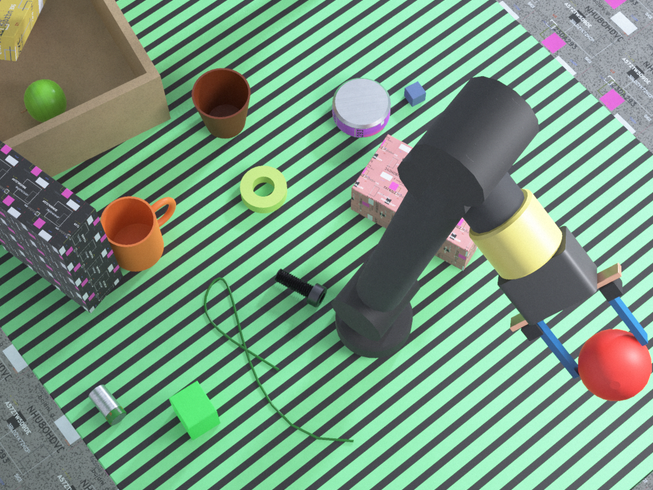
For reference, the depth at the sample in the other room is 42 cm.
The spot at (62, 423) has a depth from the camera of 256 cm.
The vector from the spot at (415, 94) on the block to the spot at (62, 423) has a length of 116 cm.
